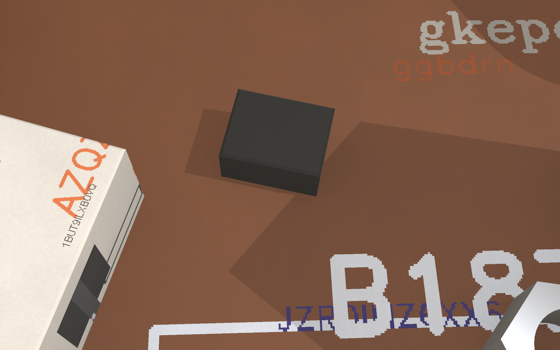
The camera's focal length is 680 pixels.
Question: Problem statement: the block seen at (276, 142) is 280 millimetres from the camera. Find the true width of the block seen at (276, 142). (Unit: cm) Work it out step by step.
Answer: Distance: about 28.0 cm (as stated)
Endpoints: (225, 131), (325, 152)
Span in the image = sqrt((325 - 225)^2 + (152 - 131)^2) = 102 px
Actual span = distance * span in the image / focal length = 28.0 * 102 / 680 = 4.2 cm
